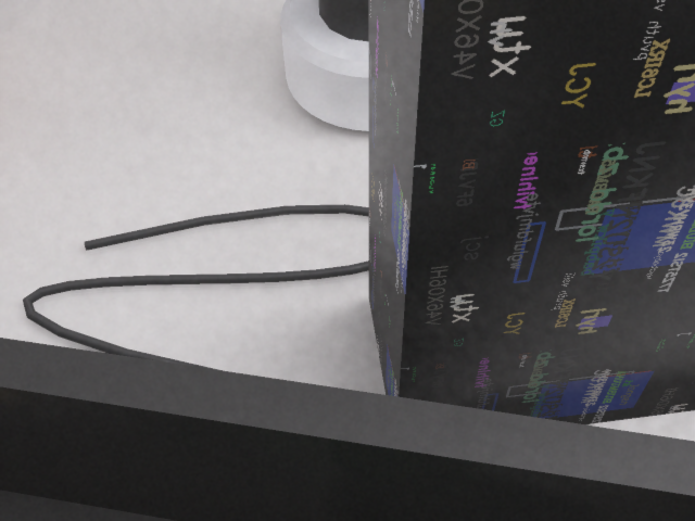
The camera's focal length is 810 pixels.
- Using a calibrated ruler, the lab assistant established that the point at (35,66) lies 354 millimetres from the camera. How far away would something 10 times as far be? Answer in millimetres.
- That comes to 3540 millimetres.
